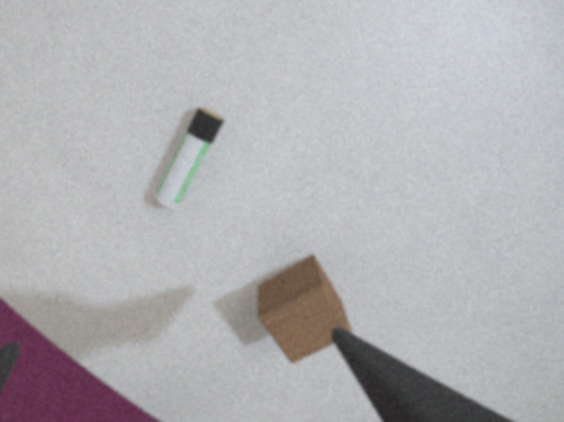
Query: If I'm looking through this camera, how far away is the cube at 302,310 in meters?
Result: 0.192
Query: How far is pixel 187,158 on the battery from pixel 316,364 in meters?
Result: 0.151
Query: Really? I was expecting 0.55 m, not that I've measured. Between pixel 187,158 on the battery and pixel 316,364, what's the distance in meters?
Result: 0.151
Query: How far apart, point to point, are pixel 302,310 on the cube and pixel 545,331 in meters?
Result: 0.204
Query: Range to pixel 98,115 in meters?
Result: 0.189
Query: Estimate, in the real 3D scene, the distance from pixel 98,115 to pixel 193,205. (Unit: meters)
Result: 0.068
